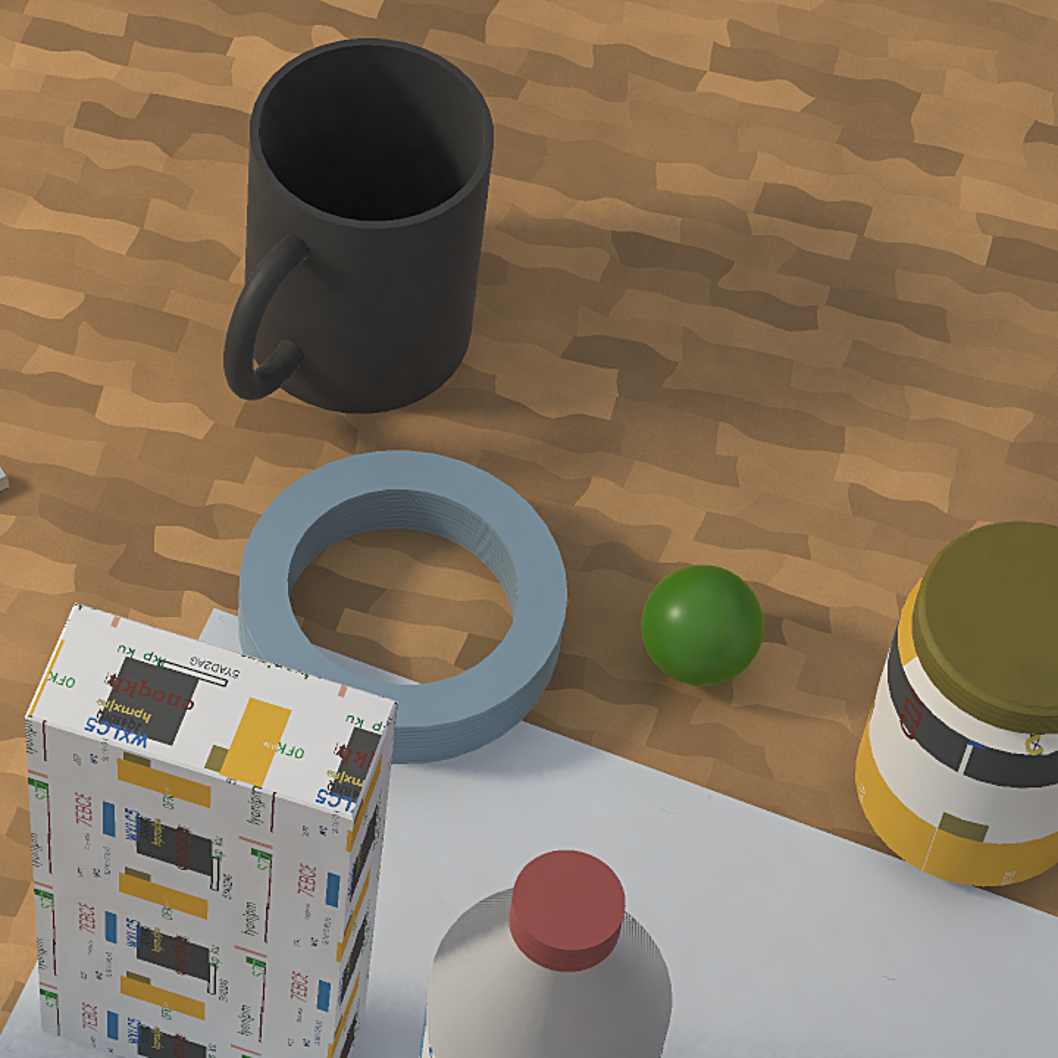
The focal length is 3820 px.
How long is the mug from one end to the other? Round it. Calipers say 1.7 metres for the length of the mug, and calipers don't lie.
It looks closer to 0.13 metres, so I'd double-check that 1.7 metres.
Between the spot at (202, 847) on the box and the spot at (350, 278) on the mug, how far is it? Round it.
~0.27 metres
